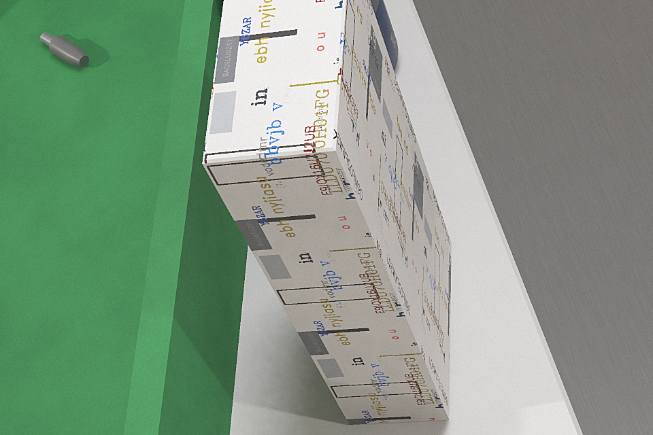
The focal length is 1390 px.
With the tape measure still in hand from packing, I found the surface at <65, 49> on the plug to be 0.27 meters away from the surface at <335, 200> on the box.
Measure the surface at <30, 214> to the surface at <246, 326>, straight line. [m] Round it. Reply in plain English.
Straight-line distance, the surface at <30, 214> to the surface at <246, 326>: 0.11 meters.
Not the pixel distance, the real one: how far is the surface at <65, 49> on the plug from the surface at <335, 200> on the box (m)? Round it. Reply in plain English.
Straight-line distance, the surface at <65, 49> on the plug to the surface at <335, 200> on the box: 0.27 meters.
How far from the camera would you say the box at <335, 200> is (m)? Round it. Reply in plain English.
The camera is separated from the box at <335, 200> by 0.36 meters.
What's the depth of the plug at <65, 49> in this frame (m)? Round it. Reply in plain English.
The depth of the plug at <65, 49> is 0.59 meters.
